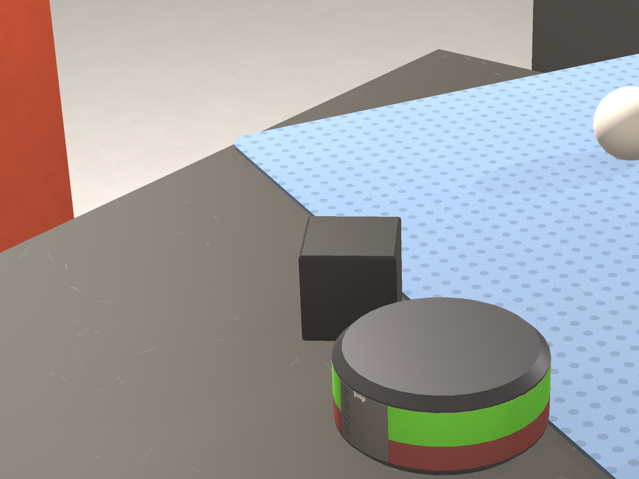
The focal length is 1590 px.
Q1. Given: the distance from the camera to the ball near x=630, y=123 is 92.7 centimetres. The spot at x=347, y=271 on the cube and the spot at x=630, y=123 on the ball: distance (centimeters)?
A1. 25.3

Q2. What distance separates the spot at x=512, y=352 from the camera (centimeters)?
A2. 67.7

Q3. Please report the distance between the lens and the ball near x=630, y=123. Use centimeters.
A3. 92.7

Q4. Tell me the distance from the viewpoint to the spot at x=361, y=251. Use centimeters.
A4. 75.8

